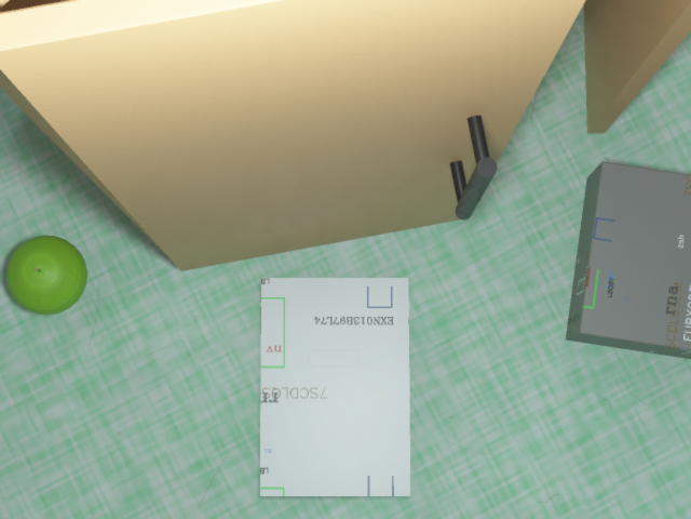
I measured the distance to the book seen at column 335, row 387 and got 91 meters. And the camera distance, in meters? About 1.136 meters, going by the photo. Is 91 meters a typo?
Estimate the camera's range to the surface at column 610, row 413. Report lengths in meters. approximately 1.149 meters
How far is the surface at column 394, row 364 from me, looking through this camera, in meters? approximately 1.139 meters
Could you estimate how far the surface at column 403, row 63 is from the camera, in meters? approximately 0.642 meters
